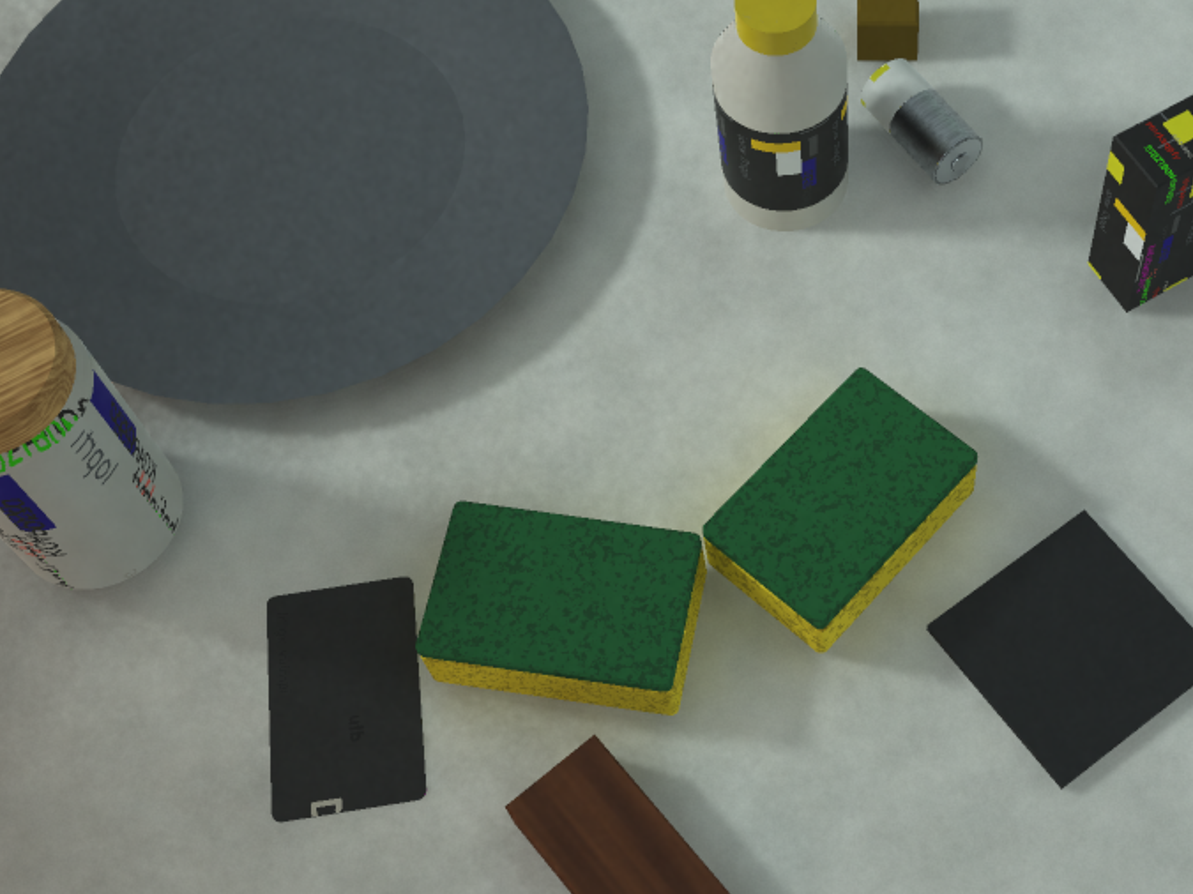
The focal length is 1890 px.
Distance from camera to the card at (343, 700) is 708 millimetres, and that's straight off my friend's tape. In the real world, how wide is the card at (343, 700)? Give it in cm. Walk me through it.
Distance from the camera: about 70.8 cm, as given
Opposite edges: (268, 703), (420, 694)
Apparent size = sqrt((420 - 268)^2 + (703 - 694)^2) = 152 px
Physical size = distance from the camera * apparent size / focal length = 70.8 * 152 / 1890 = 5.7 cm
